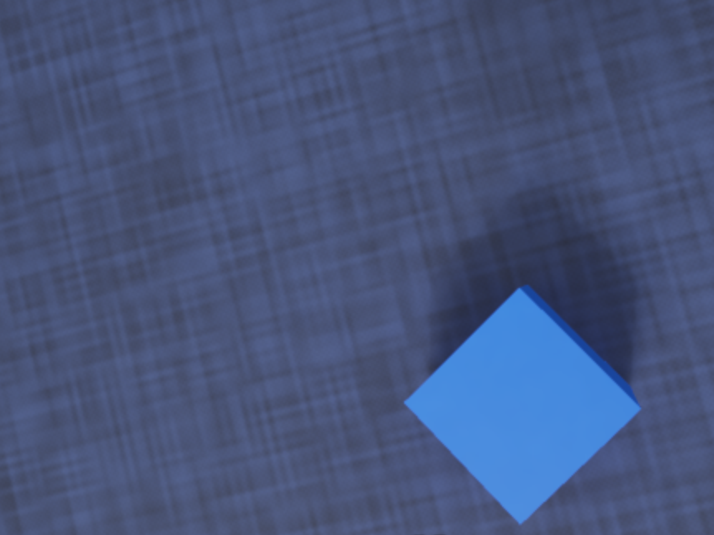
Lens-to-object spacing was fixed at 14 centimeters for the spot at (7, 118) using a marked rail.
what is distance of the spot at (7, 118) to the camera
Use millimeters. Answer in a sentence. No need to estimate: it's 140 millimetres.
